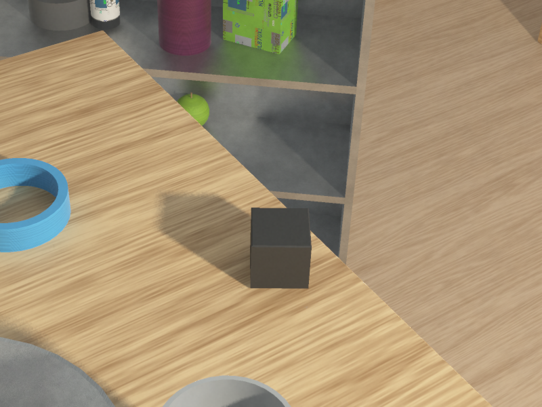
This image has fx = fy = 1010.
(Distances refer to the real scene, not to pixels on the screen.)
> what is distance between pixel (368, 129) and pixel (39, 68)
approx 1253 millimeters
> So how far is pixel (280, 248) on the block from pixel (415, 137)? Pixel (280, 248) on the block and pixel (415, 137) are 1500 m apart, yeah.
Roughly 1451 millimeters. The 1500 m figure must have the wrong number or unit.
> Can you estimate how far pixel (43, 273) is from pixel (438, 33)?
It's about 1868 millimeters.
